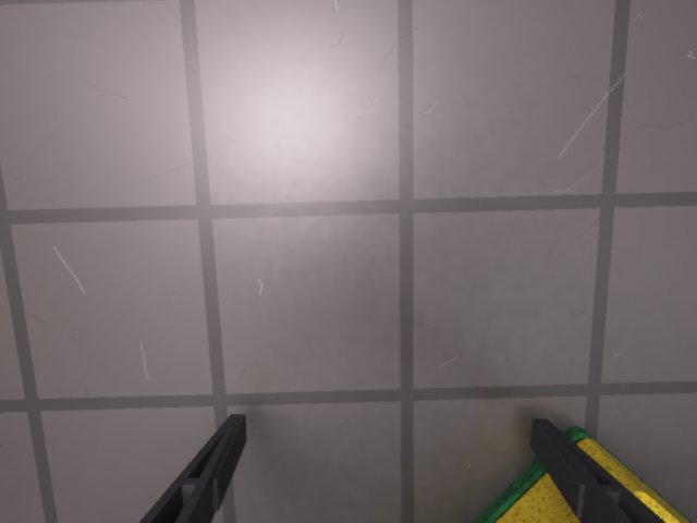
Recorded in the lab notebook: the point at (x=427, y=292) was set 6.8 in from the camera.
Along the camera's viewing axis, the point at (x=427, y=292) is 6.8 in out.
